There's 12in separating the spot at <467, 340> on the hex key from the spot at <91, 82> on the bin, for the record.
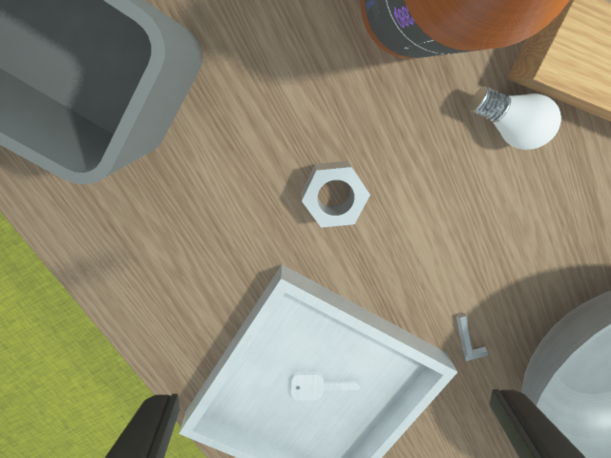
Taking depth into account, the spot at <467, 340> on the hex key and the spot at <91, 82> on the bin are 12in apart.
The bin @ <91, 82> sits 9.5in from the camera.
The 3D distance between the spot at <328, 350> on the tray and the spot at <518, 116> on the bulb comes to 7.9in.
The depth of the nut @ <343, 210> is 10.4in.
